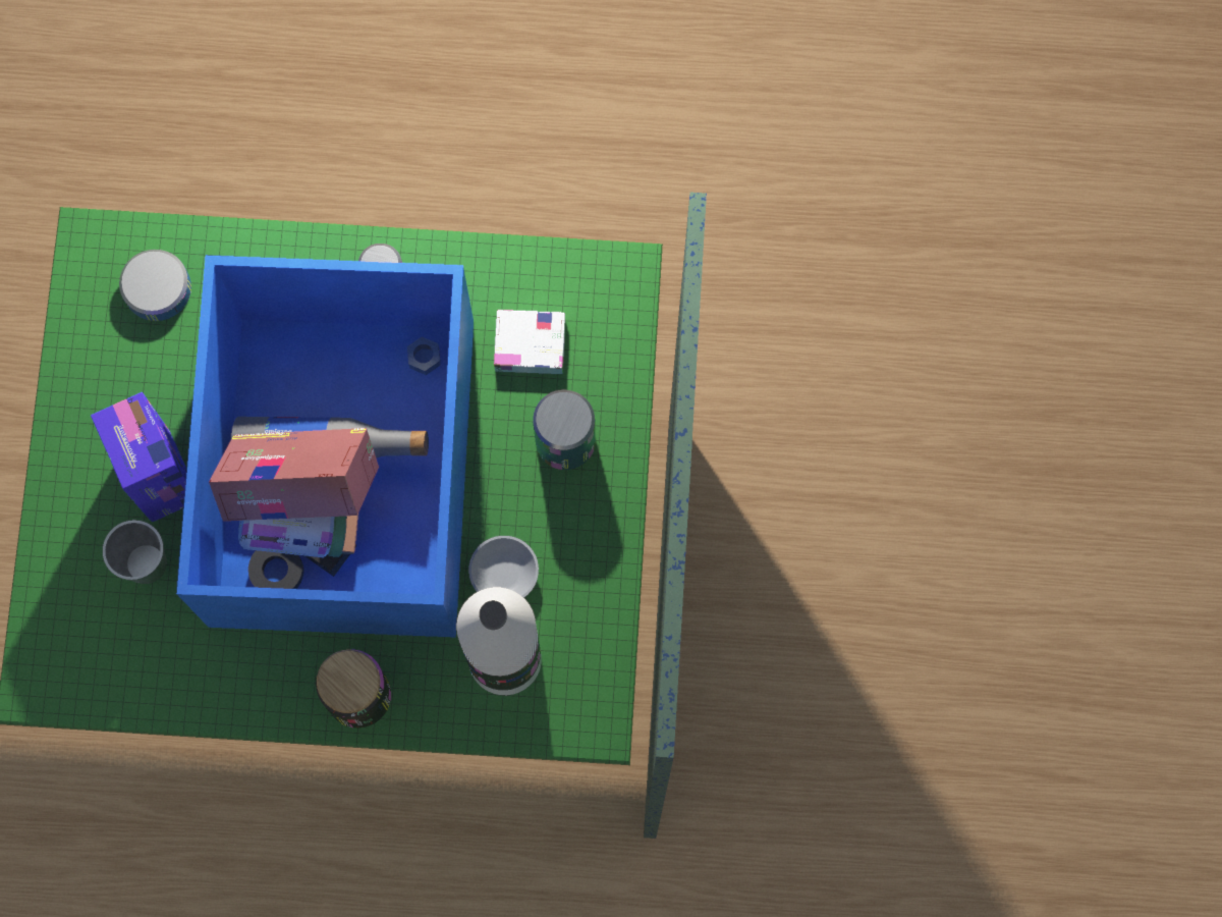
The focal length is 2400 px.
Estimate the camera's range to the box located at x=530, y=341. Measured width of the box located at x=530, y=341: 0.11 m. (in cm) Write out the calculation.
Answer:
Real size = 11.0 cm (your figure)
Edge pixels: (496, 340), (563, 343)
Size in pixels = √((563 − 496)² + (343 − 340)²) = 67 px
Distance = focal length × real size / size in pixels = 2400 × 11.0 / 67 = 394.0 cm
